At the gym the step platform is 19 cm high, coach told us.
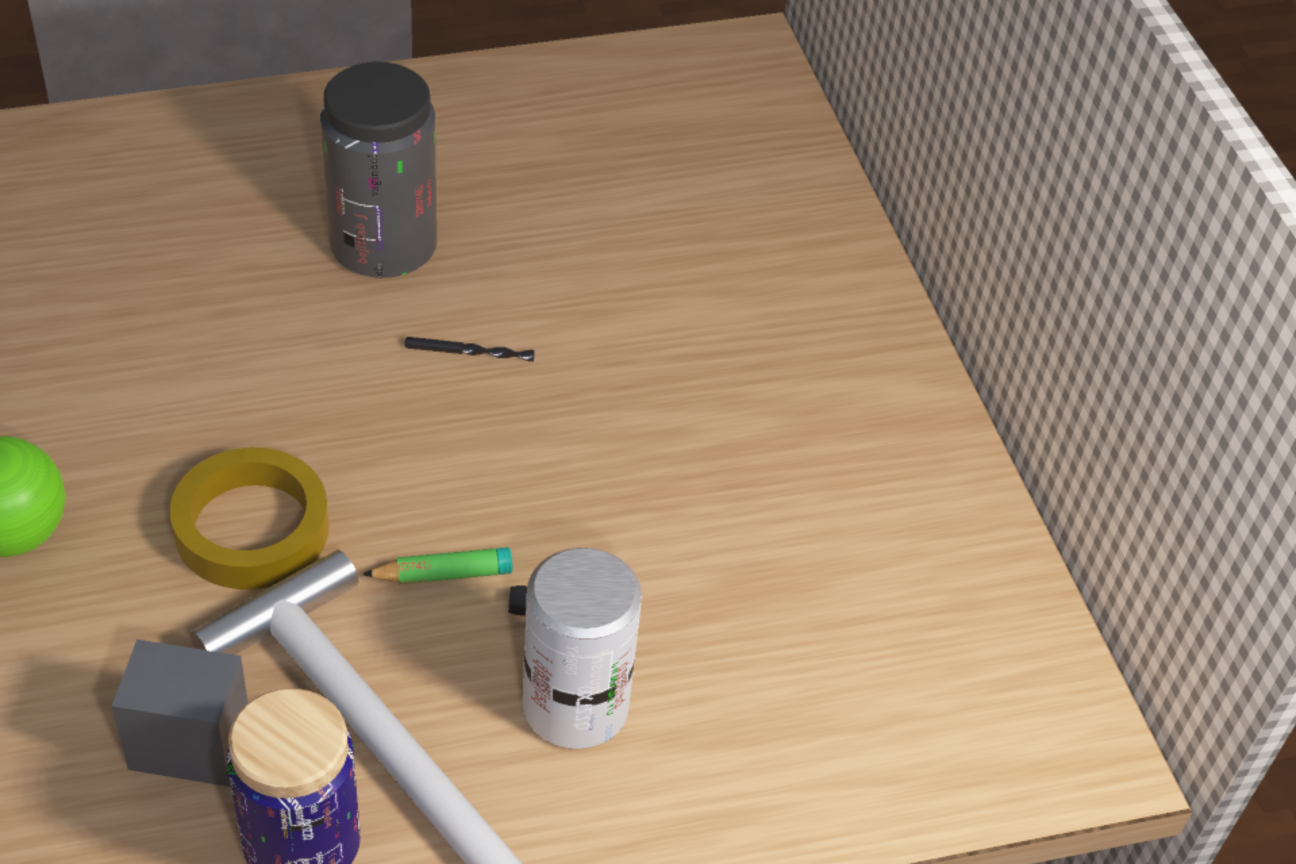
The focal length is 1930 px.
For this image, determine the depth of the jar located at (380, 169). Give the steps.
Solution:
Real size ~ 15.4 cm
Endpoints: (376, 62), (382, 277)
Size in pixels = sqrt((382 - 376)**2 + (277 - 62)**2) = 215 px
Depth = focal length * real size / size in pixels = 1930 * 15.4 / 215 = 138.2 cm
